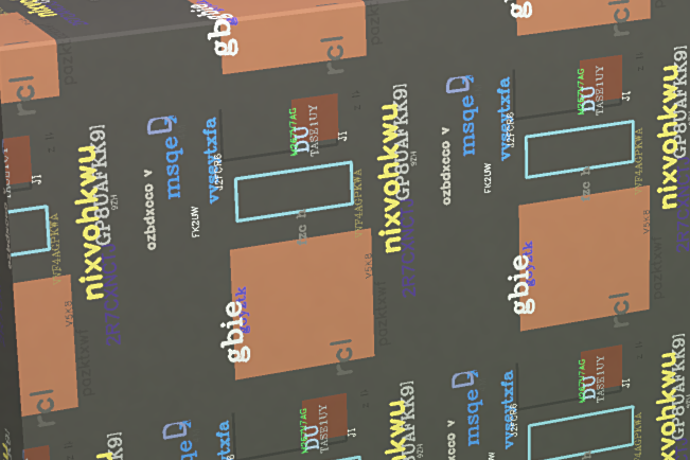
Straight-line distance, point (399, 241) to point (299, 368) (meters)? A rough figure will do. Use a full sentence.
Measured point to point, point (399, 241) and point (299, 368) are 0.04 m apart.
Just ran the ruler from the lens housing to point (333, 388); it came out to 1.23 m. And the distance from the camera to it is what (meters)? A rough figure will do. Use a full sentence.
Seen from the camera, point (333, 388) lies at a depth of 1.23 m.
